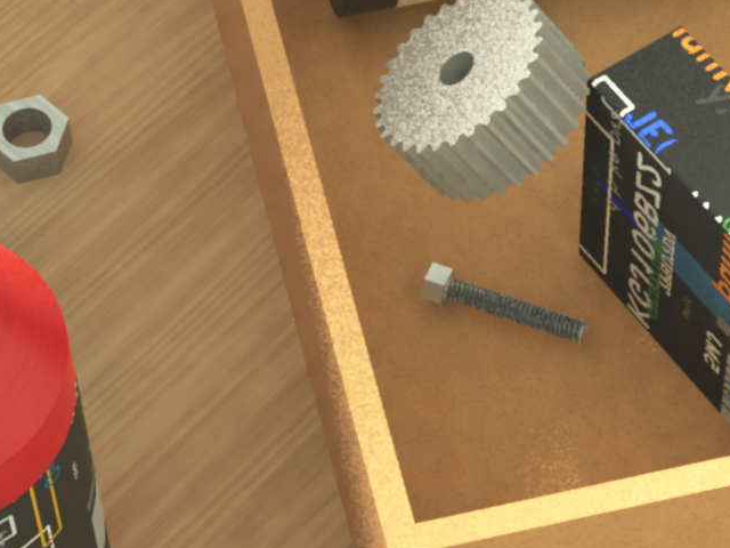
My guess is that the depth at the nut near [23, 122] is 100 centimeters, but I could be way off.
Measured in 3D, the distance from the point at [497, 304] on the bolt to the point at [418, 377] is 3 centimeters.
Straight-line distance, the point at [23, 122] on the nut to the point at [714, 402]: 20 centimeters.
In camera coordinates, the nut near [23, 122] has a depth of 81 centimeters.
